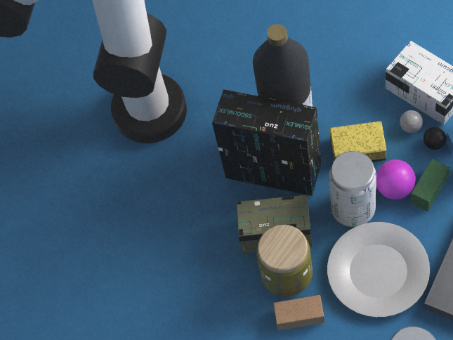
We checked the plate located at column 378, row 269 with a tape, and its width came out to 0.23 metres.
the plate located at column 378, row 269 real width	0.23 metres
